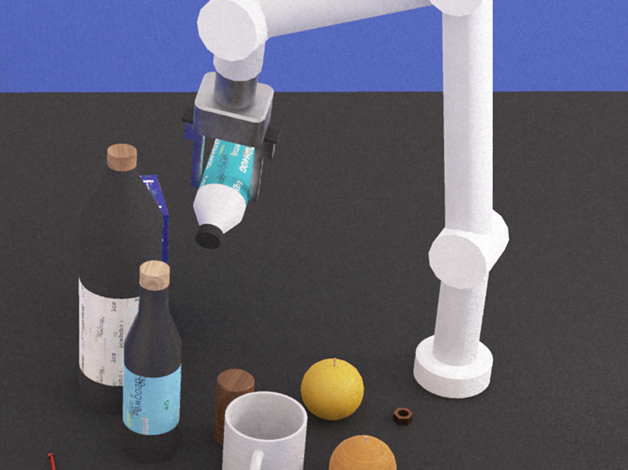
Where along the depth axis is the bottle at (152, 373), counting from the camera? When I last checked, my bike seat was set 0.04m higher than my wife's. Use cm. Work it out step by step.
Real size ~ 5.9 cm
Endpoints: (123, 361), (180, 362)
Size in pixels = sqrt((180 - 123)**2 + (362 - 361)**2) = 57 px
Focal length ~ 1790 px
Distance = focal length * real size / size in pixels = 1790 * 5.9 / 57 = 185.3 cm
